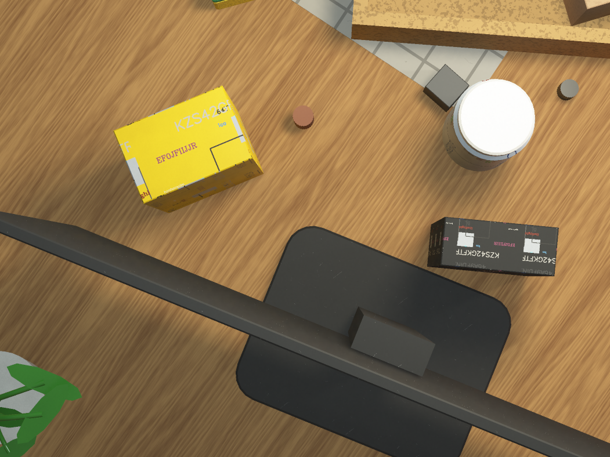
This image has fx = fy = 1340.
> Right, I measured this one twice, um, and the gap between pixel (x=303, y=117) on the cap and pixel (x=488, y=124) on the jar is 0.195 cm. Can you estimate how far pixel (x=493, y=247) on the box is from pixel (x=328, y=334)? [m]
0.15 m
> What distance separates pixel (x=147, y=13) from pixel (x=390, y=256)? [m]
0.319 m
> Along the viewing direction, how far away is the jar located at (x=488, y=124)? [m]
1.093 m
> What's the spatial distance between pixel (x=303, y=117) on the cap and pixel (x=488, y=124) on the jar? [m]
Roughly 0.195 m. The 0.195 cm figure must have the wrong number or unit.
